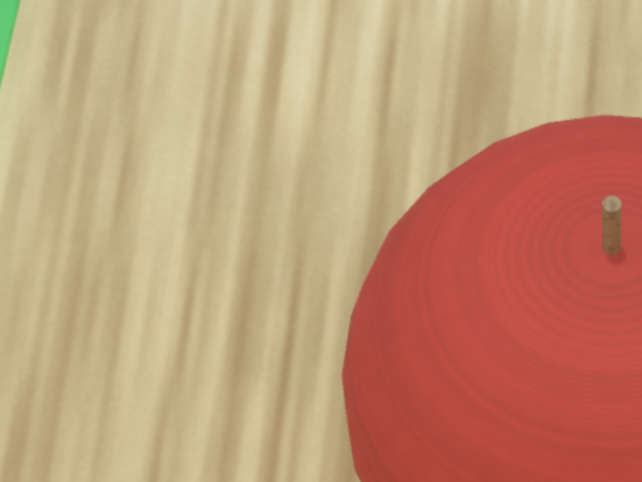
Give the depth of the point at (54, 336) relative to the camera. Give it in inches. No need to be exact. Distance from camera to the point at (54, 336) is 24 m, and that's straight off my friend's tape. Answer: It looks closer to 24 inches, so I'd double-check that 24 m.
